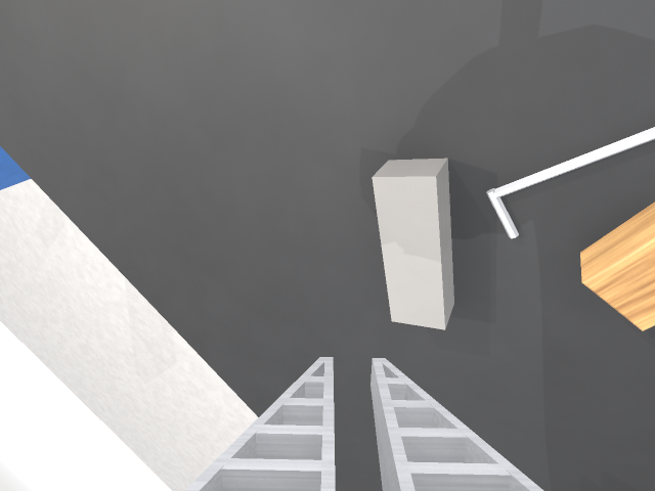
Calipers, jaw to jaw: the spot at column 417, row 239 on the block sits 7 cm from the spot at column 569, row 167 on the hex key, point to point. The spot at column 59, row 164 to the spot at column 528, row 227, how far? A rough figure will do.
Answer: roughly 35 cm
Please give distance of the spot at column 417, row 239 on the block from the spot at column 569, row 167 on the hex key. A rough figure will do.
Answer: 7 cm
